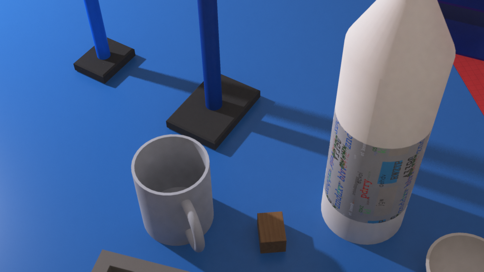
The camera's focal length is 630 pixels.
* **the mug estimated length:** 4.6 in
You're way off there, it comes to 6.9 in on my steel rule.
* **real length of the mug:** 6.9 in
